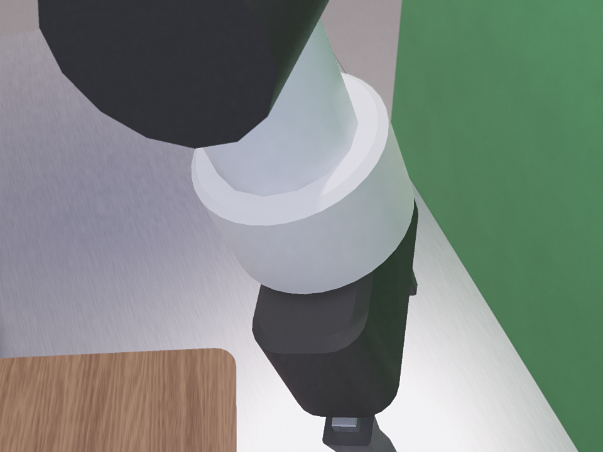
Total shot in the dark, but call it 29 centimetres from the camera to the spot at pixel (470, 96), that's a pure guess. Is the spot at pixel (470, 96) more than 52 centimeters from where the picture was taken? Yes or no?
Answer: yes
